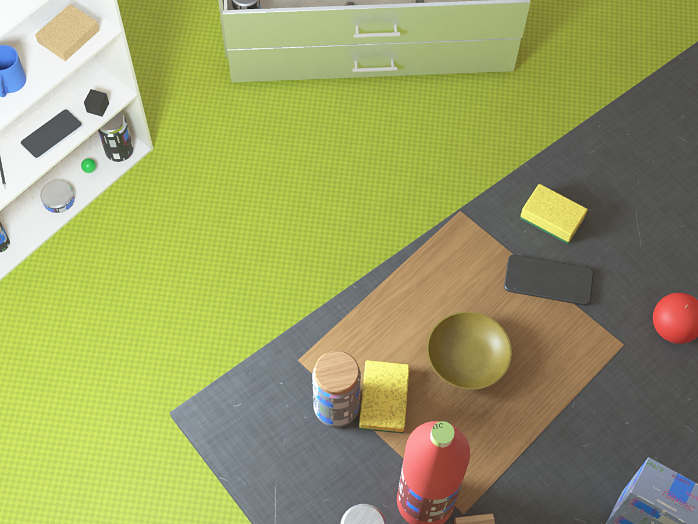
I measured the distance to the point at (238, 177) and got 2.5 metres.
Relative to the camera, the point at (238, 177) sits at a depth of 2.5 metres.
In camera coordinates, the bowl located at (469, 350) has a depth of 1.52 metres.
